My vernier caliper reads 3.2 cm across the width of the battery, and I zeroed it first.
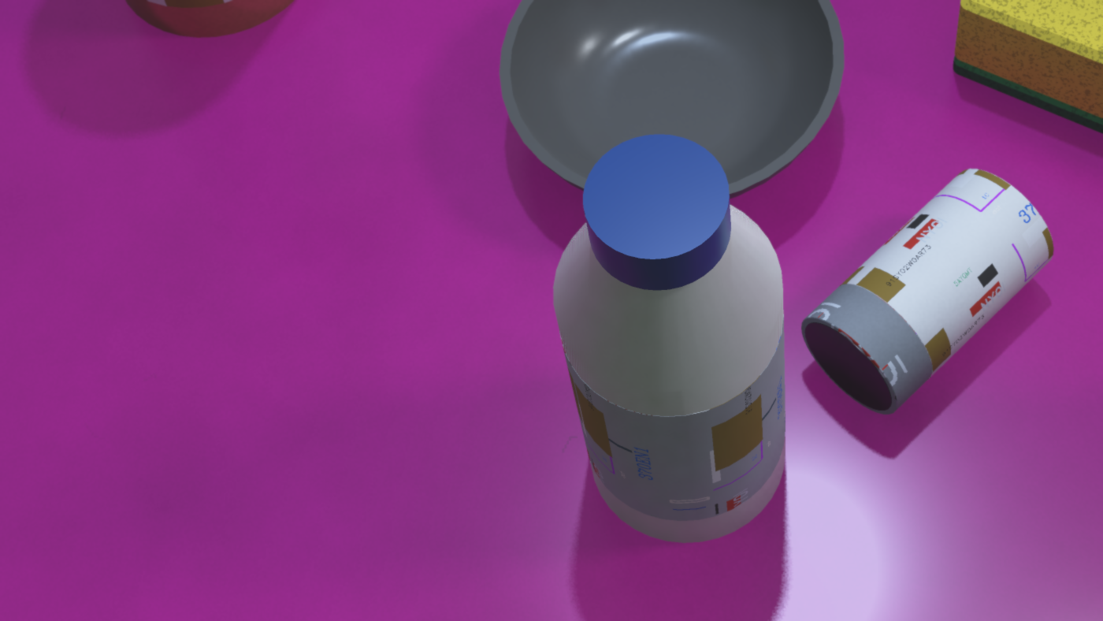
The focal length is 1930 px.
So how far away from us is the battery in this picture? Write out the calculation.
Real span: about 3.2 cm (as stated)
Endpoints: (885, 243), (973, 335)
Apparent span = sqrt((973 - 885)^2 + (335 - 243)^2) = 127 px
Distance = focal length * real span / apparent span = 1930 * 3.2 / 127 = 48.6 cm
